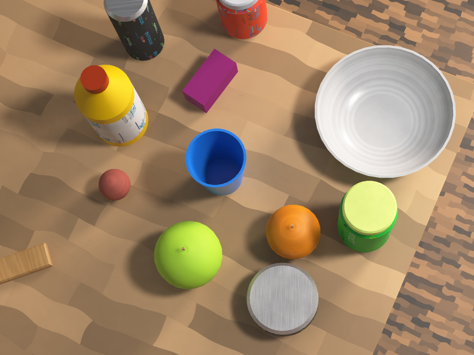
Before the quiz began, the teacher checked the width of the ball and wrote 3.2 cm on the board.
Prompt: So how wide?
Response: 3.2 cm.

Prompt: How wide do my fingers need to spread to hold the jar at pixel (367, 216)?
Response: Around 5.3 cm.

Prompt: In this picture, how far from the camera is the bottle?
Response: Around 88.1 cm.

